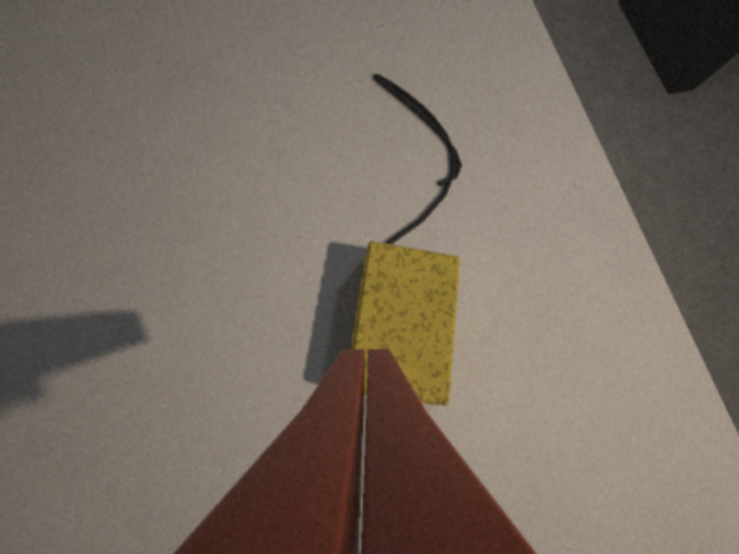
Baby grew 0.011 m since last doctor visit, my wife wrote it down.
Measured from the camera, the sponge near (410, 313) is 0.228 m away.
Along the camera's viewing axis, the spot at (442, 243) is 0.277 m out.
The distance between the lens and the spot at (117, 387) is 0.228 m.
